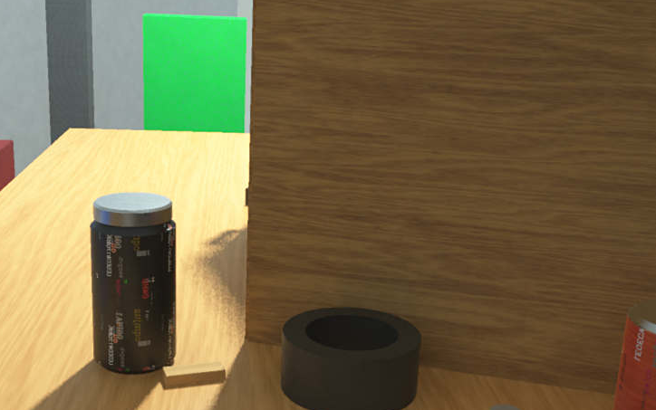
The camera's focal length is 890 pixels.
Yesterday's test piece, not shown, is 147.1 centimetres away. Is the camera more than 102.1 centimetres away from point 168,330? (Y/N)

N

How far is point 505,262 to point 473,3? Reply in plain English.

Going straight from point 505,262 to point 473,3 covers 21.1 centimetres.

